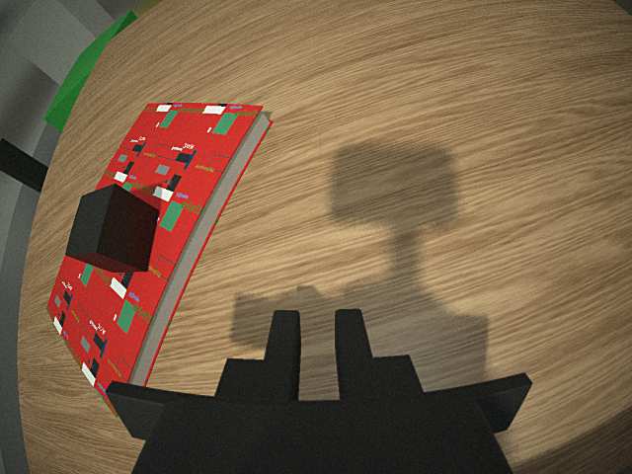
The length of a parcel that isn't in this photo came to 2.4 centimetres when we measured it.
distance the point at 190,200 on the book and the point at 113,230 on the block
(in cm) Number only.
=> 4.9
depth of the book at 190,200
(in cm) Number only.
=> 17.1
